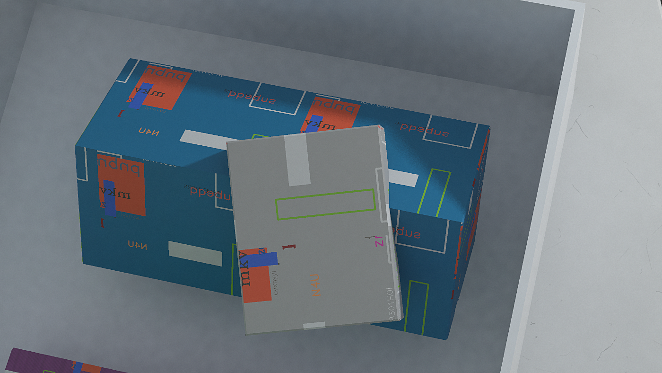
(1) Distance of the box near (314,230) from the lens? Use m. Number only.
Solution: 0.707
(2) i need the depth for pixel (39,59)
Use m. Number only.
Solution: 0.863
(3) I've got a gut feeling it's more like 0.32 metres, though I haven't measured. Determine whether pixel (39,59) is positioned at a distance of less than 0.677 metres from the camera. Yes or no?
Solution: no
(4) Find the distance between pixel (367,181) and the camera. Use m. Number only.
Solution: 0.705
